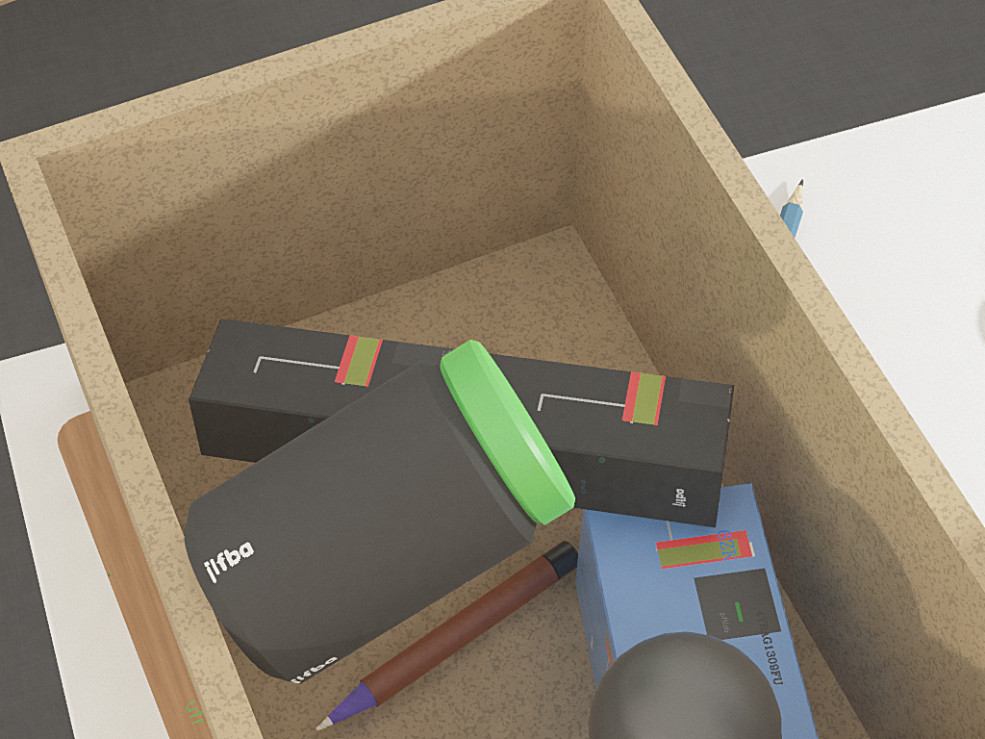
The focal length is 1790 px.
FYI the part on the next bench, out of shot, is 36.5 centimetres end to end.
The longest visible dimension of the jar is 12 centimetres.
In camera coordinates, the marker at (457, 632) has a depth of 74.7 centimetres.
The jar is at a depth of 57.2 centimetres.
